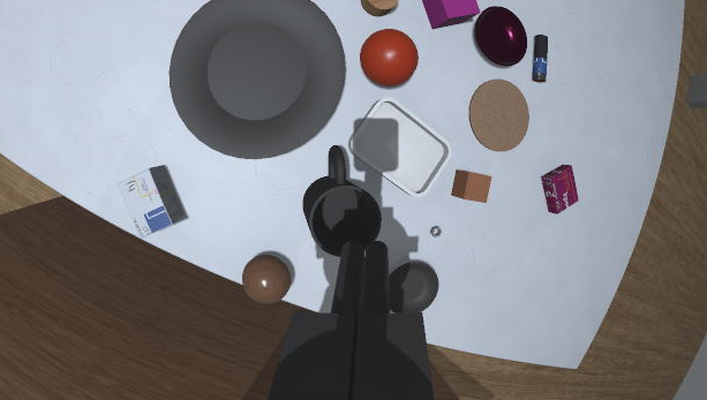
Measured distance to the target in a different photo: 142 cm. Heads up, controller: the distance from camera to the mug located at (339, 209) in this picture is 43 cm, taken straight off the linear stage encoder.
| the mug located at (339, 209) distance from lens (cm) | 43 |
